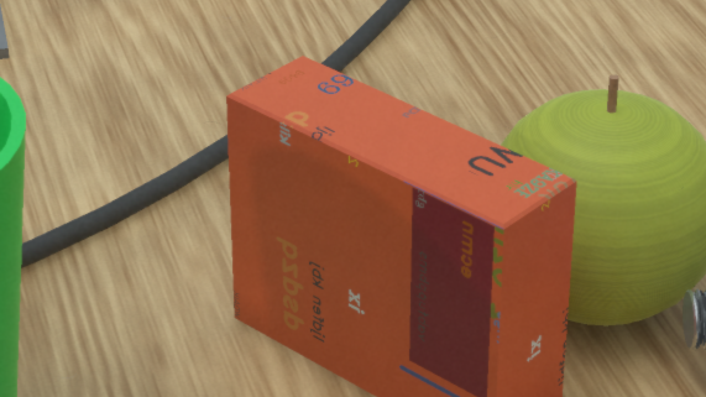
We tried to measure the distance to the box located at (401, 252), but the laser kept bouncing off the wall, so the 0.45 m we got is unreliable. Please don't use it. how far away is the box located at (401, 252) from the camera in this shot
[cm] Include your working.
Physical span ≈ 9.6 cm
Opposite edges: (230, 182), (565, 334)
Span in the image = √((565 − 230)² + (334 − 182)²) = 368 px
Focal length ≈ 2090 px
Distance = focal length × physical span / span in the image = 2090 × 9.6 / 368 = 54.5 cm
